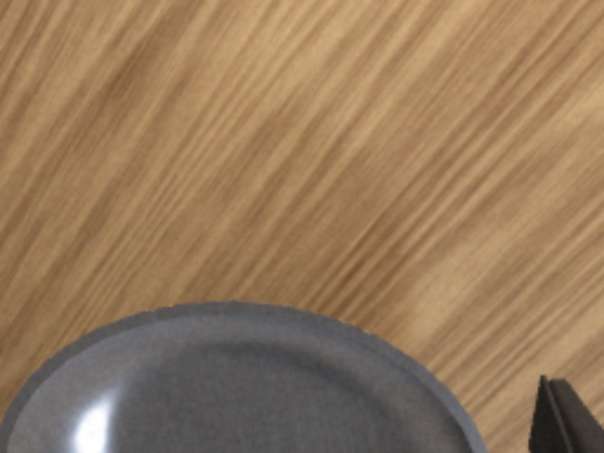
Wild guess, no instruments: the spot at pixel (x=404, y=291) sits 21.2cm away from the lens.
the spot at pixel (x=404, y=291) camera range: 19.2cm
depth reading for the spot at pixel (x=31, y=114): 17.4cm
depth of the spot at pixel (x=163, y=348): 19.3cm
